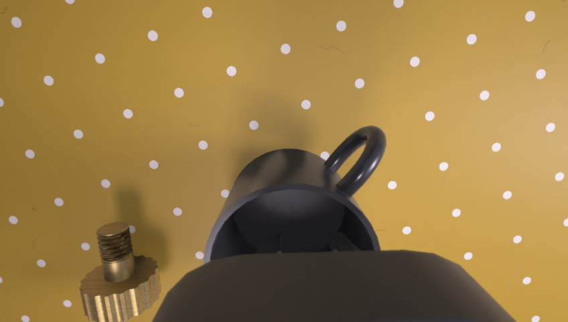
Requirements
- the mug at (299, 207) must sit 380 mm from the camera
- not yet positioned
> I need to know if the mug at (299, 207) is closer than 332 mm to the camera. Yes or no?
Yes.
